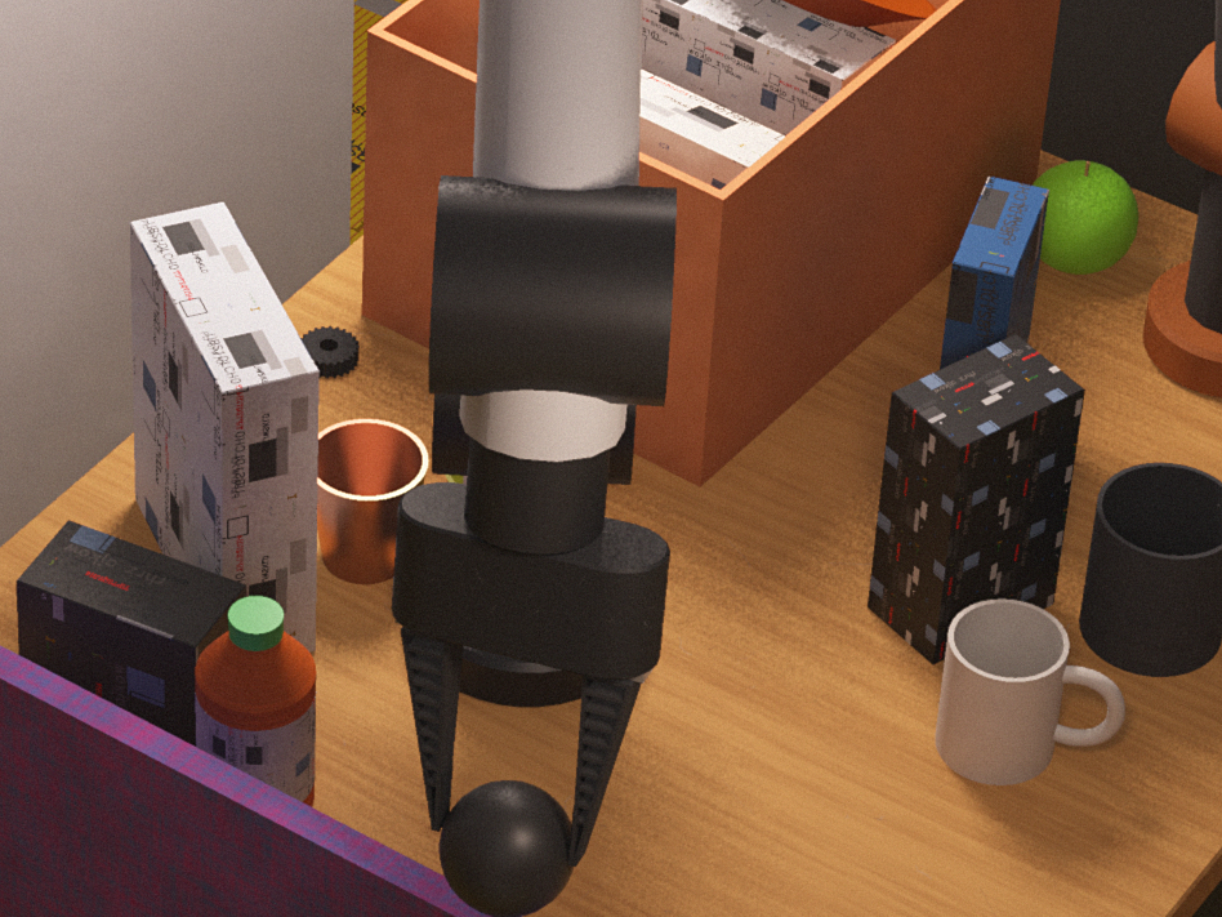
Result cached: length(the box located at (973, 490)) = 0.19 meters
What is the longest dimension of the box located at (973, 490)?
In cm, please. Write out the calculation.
True size = 19.0 cm (from the question)
Answer: 19.0 cm
